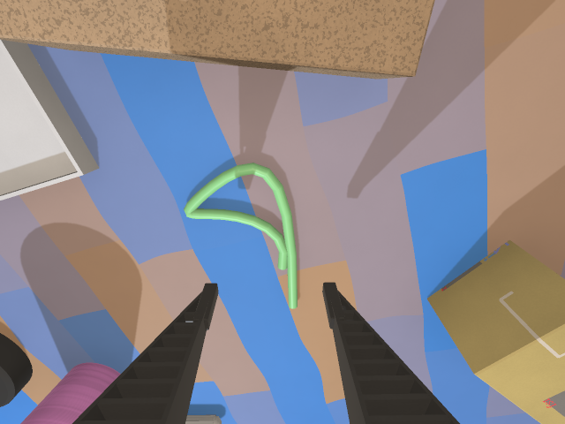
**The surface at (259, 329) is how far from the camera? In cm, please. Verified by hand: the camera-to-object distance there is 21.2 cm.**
Depth: 21.2 cm.

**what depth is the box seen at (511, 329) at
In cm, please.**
That's 14.1 cm.

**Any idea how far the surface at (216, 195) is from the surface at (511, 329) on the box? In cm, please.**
17.5 cm

